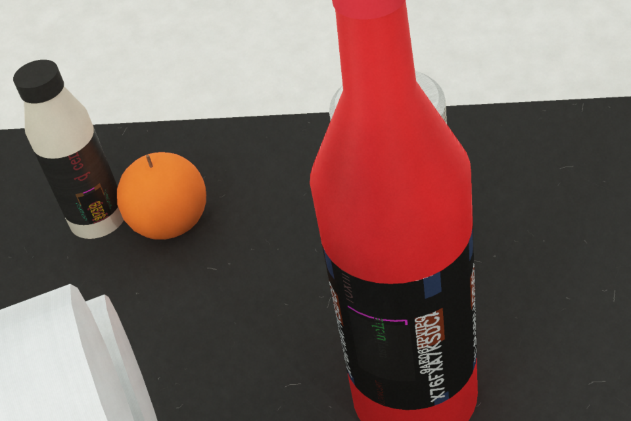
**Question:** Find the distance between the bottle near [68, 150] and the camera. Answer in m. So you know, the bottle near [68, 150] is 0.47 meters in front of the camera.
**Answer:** 0.47

